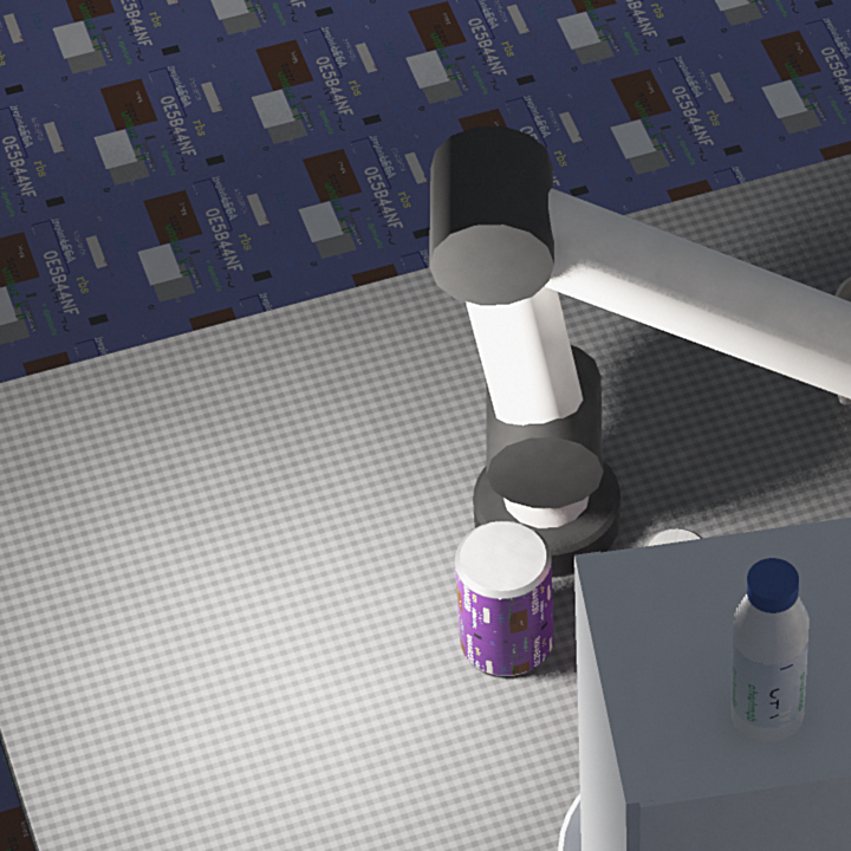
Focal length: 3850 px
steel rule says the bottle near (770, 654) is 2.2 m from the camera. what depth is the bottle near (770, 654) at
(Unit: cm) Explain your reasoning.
Distance from the camera = 220.0 cm (as stated)
Answer: 220.0 cm
